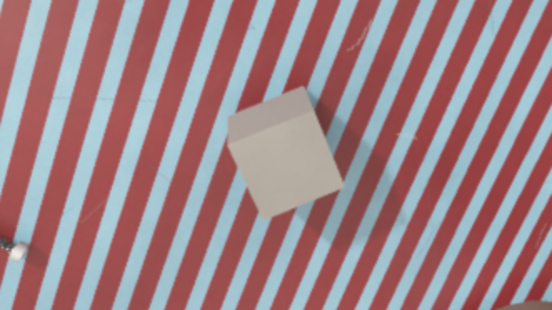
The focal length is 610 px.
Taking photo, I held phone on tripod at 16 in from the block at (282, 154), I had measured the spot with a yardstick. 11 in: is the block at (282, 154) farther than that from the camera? Yes
